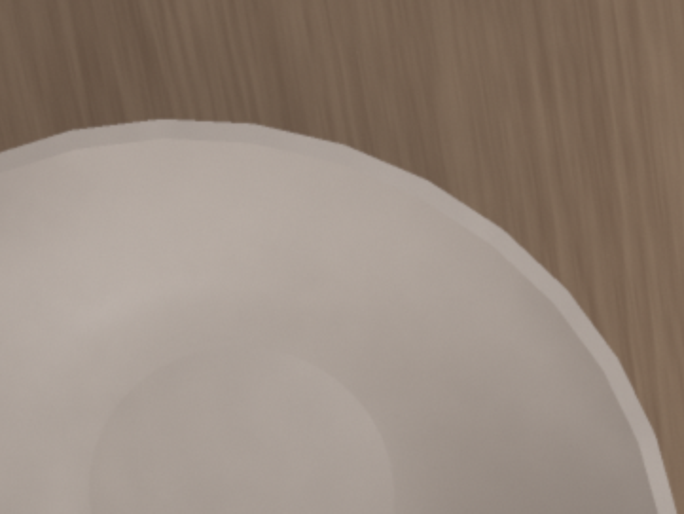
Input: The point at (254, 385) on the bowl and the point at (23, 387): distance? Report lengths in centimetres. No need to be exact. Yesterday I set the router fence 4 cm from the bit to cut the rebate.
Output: Roughly 5 cm.
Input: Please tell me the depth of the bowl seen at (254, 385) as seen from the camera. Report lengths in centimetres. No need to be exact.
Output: Roughly 18 cm.
